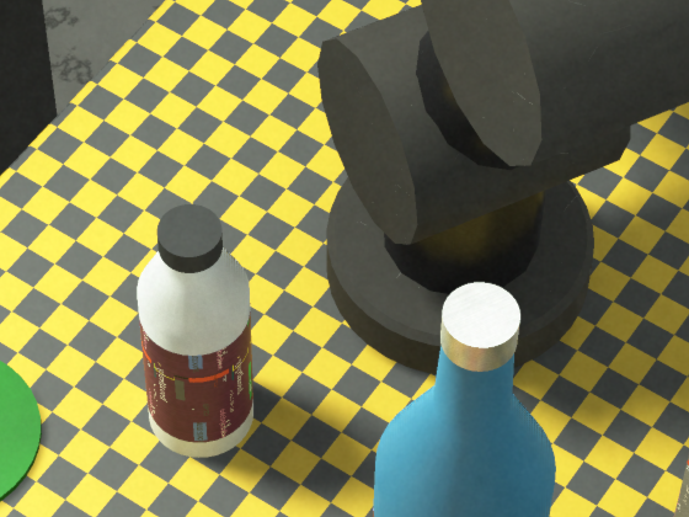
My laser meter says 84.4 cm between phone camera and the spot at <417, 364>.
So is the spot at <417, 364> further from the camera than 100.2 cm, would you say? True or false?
false
